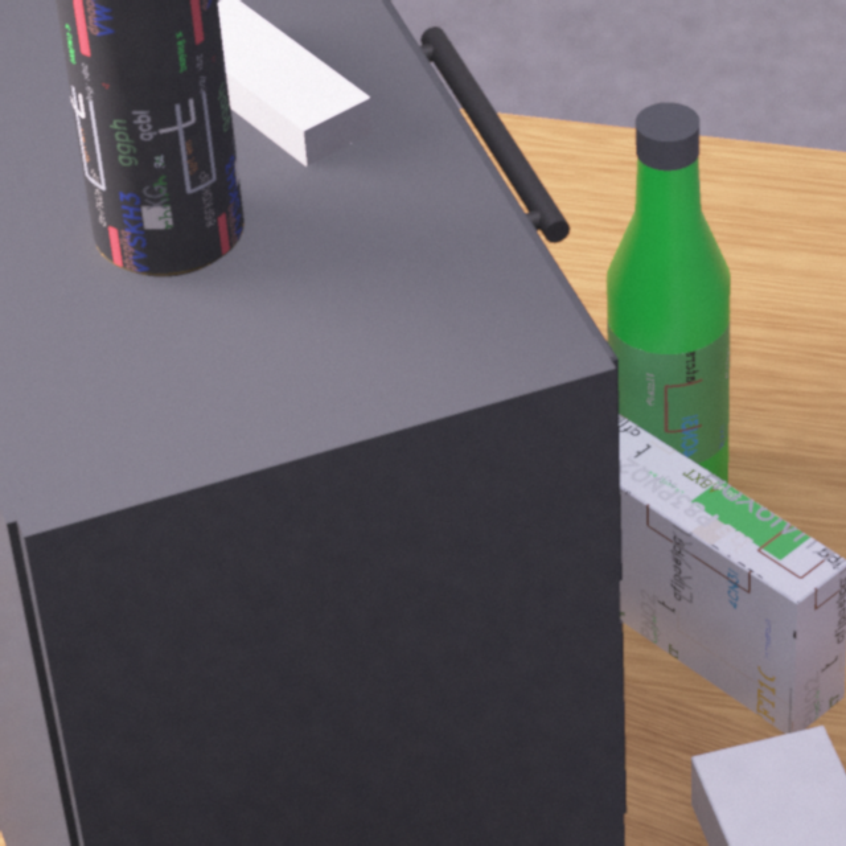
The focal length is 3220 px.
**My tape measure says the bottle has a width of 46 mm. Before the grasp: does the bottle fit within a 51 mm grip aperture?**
Yes.

